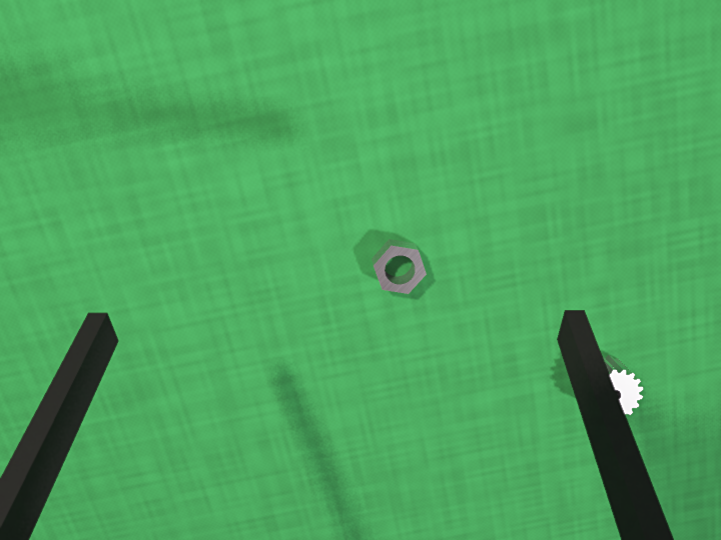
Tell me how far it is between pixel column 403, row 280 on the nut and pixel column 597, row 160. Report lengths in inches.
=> Roughly 3.1 inches
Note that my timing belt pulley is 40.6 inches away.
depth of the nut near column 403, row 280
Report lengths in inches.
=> Roughly 8.2 inches
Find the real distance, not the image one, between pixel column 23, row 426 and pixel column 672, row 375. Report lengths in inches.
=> Roughly 9.7 inches
